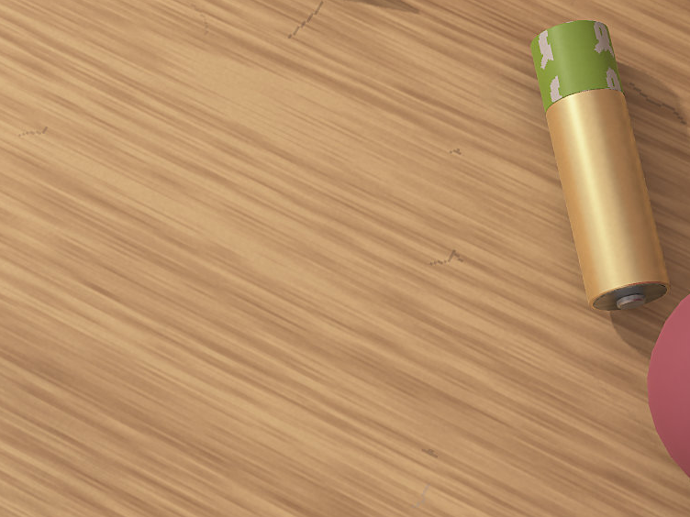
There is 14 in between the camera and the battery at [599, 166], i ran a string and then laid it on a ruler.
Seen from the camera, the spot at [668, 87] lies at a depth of 14.8 in.
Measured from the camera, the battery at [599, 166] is 14 in away.
